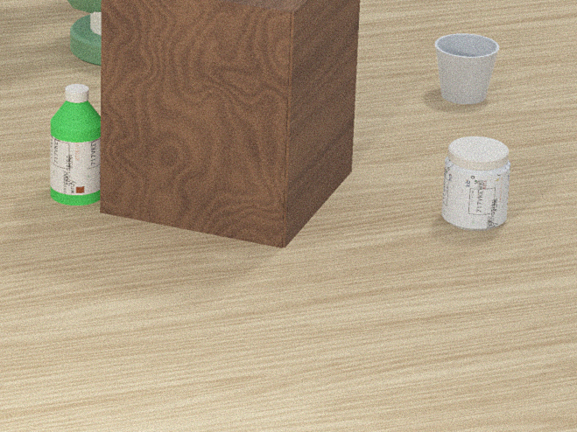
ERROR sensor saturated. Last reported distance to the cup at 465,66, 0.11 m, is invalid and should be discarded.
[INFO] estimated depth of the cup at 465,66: 3.8 m.
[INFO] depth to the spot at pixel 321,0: 3.36 m.
